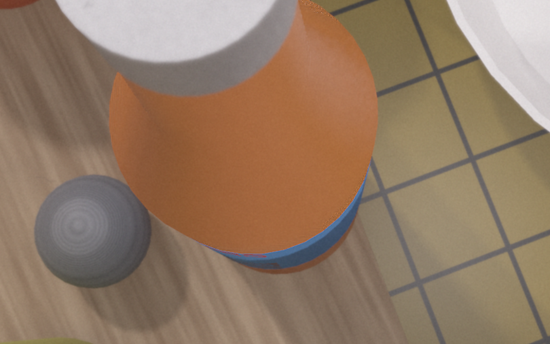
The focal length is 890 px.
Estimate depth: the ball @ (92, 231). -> About 29.9 cm.
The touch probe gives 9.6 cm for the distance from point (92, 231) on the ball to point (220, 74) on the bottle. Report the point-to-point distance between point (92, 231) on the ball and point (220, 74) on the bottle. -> 9.6 cm.
